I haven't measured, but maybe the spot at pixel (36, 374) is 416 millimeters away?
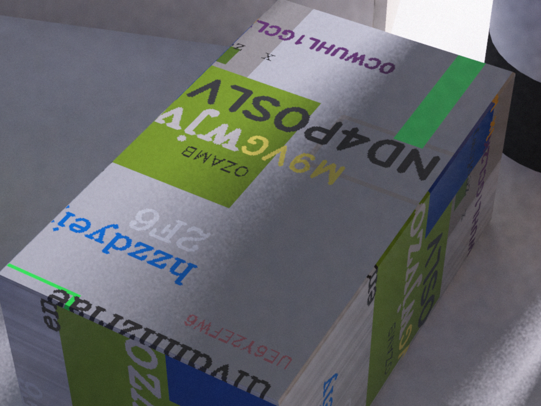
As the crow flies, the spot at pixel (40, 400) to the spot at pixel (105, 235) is 57 millimeters.
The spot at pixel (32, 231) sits 440 millimeters from the camera.
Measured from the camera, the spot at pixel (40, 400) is 361 millimeters away.
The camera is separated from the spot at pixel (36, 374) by 353 millimeters.
